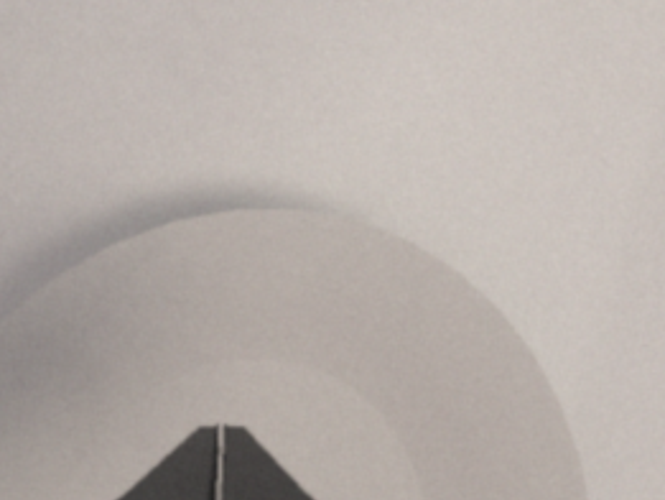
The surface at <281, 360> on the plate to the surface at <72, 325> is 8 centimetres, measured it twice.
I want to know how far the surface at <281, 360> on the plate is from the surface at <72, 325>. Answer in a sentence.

It comes to 8 centimetres.

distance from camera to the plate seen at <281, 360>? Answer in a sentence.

That's 29 centimetres.

